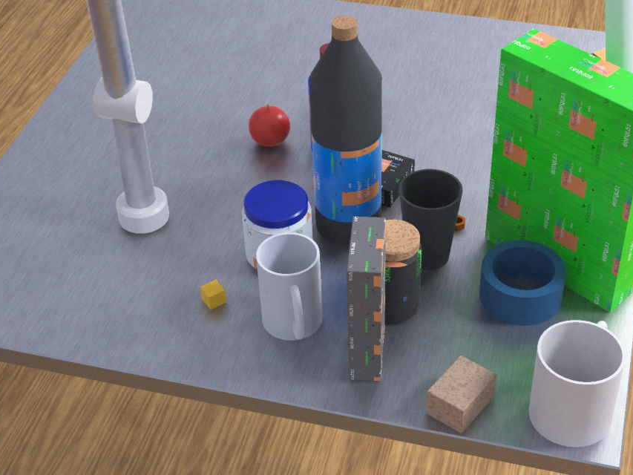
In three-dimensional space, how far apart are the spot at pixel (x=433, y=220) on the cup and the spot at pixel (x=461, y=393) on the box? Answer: 0.8 feet
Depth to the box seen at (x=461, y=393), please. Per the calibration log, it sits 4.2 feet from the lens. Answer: 4.2 feet
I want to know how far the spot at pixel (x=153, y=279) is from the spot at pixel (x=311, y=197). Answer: 0.8 feet
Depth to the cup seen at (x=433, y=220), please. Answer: 4.6 feet
